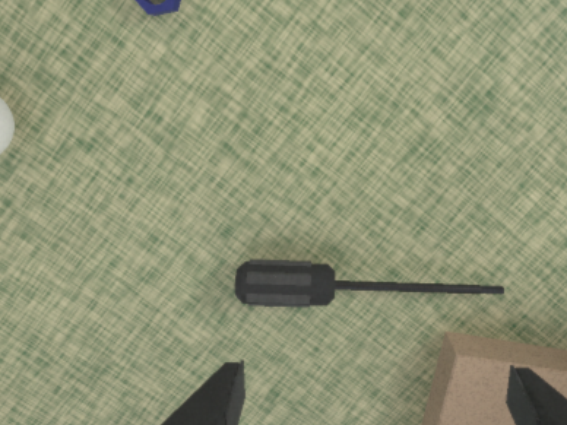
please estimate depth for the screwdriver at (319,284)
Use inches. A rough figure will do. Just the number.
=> 8
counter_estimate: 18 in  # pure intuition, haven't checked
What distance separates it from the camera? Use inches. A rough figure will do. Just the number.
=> 8
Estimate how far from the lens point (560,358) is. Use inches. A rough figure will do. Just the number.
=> 9
